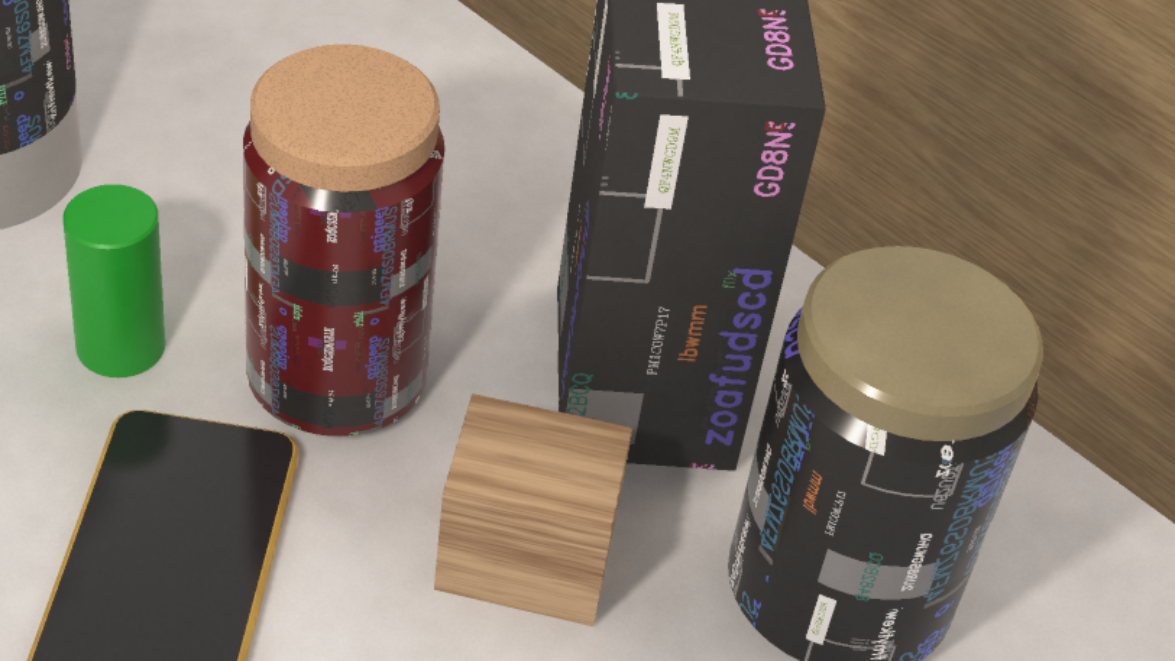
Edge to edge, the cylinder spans 3.3 cm.
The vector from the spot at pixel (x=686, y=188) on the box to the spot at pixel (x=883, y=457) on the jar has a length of 10.7 cm.
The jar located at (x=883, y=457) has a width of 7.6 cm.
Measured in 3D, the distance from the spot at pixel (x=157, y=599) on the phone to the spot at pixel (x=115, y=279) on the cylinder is 12 cm.
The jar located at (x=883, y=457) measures 7.6 cm across.
